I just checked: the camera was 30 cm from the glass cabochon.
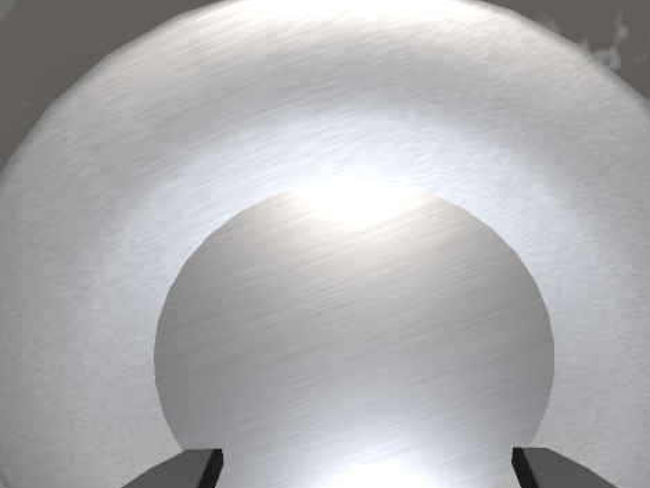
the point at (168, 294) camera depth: 18.7 cm.
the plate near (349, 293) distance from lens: 18.3 cm.
